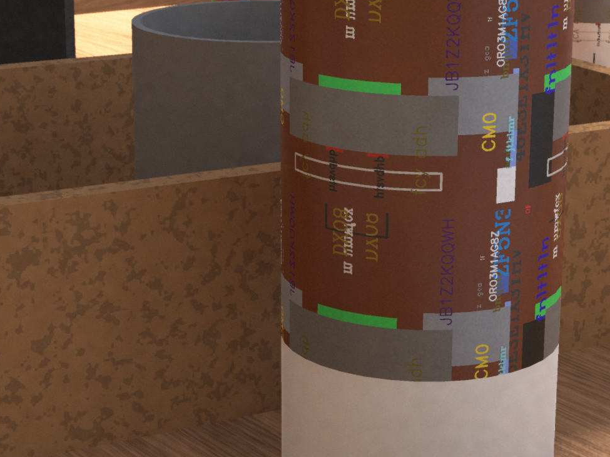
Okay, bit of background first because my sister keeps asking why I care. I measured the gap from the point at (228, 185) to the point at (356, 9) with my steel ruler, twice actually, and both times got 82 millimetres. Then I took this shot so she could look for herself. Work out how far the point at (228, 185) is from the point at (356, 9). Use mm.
82 millimetres
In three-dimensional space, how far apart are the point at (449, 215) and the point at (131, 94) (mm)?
Approximately 240 millimetres
